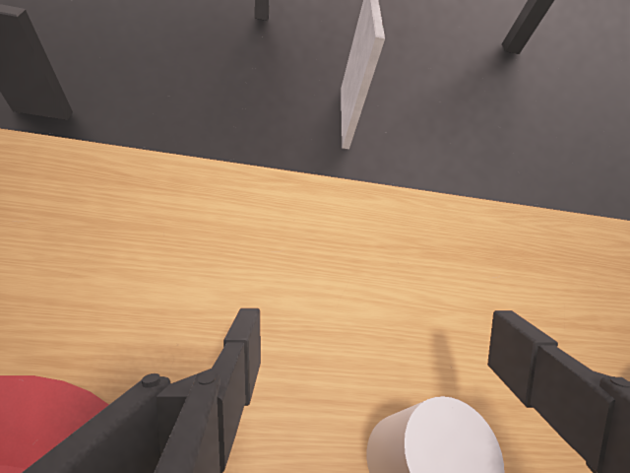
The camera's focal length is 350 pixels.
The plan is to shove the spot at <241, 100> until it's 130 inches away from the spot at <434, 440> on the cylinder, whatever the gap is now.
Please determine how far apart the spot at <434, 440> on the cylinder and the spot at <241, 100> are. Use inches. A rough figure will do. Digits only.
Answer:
68
